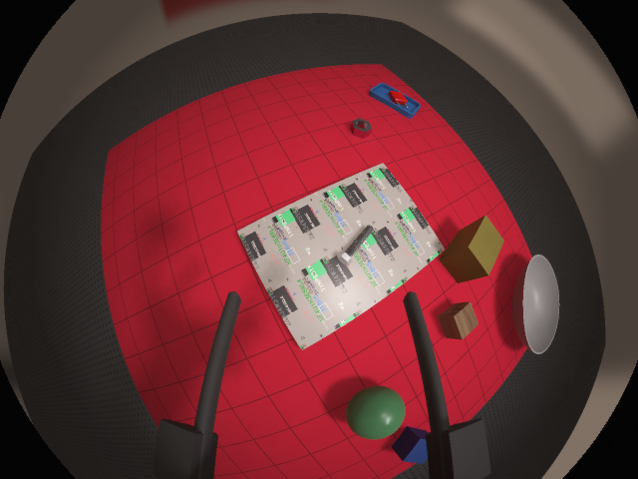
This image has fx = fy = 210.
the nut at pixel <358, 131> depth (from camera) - 31.8 cm
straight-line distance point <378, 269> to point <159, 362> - 31.6 cm
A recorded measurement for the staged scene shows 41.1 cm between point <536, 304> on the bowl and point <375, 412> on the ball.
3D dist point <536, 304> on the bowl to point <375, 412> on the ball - 41.1 cm
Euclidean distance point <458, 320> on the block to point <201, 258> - 33.4 cm
